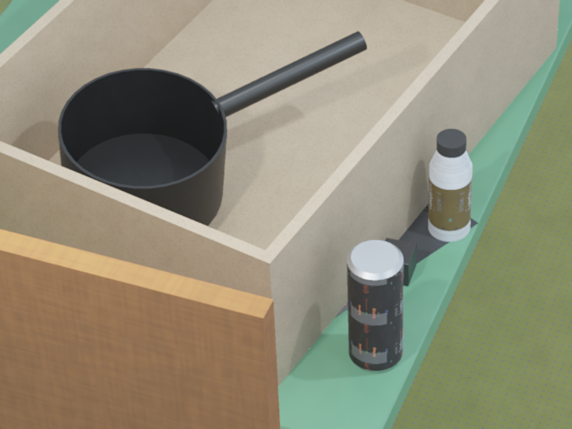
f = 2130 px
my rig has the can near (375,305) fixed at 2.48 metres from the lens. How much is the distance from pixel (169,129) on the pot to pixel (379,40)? 0.39 metres
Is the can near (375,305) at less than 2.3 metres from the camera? no
